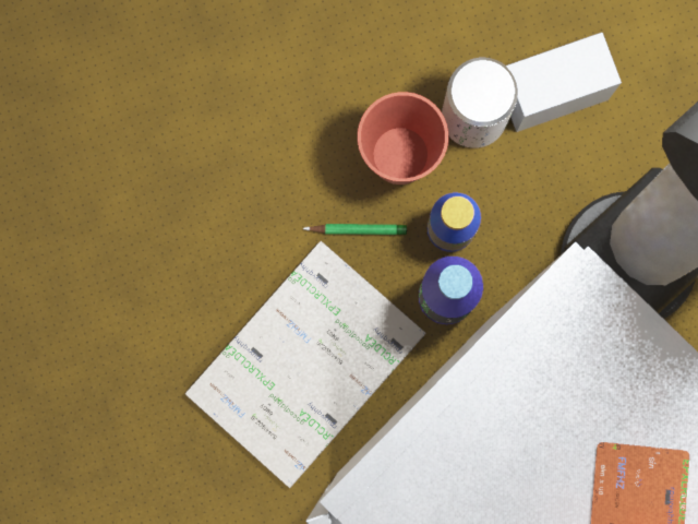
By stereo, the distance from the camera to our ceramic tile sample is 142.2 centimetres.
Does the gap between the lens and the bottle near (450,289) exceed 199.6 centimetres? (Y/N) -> N
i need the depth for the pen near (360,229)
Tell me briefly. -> About 157.4 centimetres.
